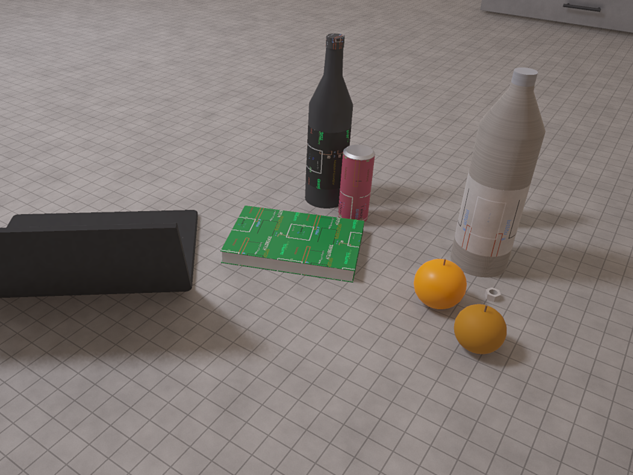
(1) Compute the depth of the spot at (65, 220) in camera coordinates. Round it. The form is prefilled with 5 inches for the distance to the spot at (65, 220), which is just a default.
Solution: About 39 inches
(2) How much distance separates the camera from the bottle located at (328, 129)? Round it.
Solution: About 39 inches
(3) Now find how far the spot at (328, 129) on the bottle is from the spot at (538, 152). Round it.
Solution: About 13 inches
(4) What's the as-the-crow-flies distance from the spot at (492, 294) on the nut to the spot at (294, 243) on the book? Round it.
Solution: About 12 inches
